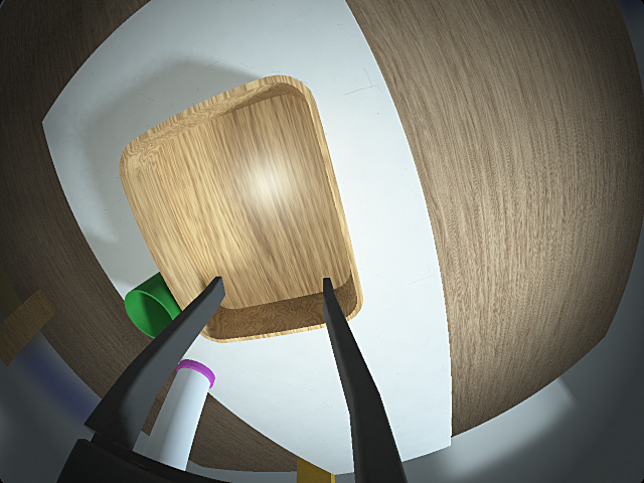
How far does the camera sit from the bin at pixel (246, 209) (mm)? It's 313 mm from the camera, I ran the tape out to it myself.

313 mm

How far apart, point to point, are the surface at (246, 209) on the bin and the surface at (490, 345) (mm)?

Roughly 2471 mm

